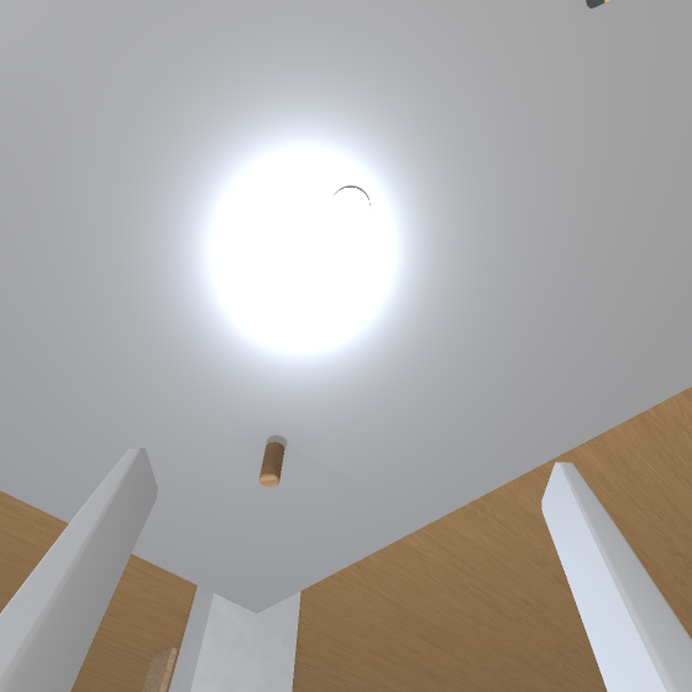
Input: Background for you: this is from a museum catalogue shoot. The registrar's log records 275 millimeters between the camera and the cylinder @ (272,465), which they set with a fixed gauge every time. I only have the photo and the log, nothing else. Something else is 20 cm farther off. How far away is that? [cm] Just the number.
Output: 47.5
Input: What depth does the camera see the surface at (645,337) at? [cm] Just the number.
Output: 24.5
